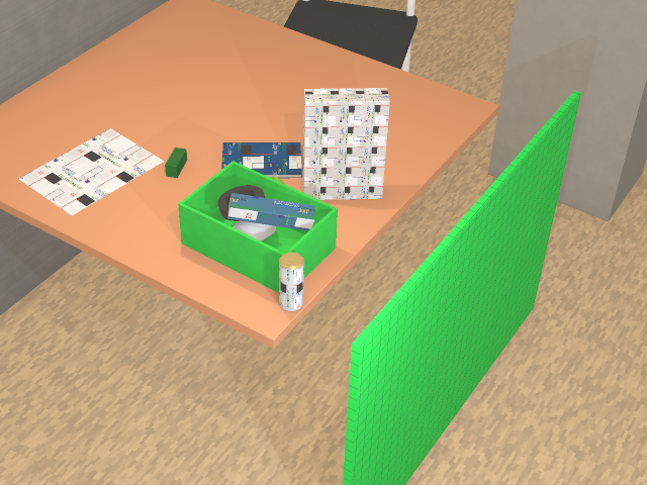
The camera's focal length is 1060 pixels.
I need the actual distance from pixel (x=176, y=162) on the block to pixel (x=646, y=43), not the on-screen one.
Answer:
150 cm
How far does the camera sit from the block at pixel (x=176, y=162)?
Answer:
264 cm
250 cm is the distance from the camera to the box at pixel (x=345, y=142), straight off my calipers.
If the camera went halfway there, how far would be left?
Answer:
125 cm
